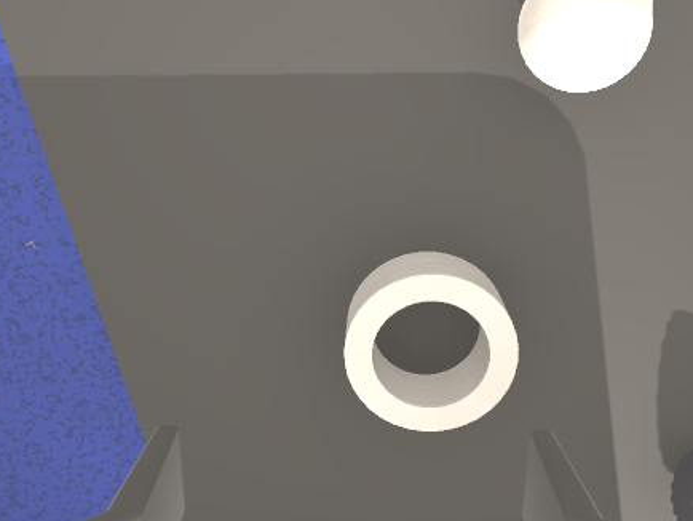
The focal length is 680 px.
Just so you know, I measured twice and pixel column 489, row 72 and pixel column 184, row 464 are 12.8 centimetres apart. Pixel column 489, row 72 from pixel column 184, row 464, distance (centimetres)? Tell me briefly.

According to the information above, 12.8 centimetres.

